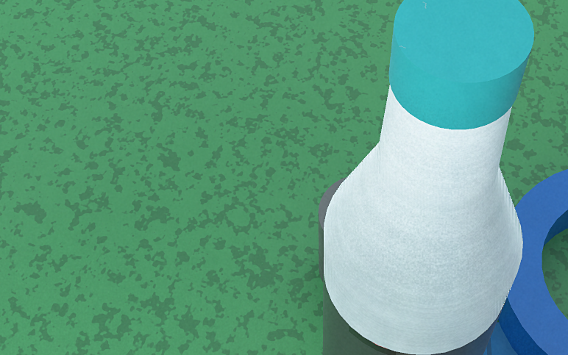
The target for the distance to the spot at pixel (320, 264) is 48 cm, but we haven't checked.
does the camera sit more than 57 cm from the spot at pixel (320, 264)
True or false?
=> False
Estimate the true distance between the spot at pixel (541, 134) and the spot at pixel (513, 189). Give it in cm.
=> Around 4 cm
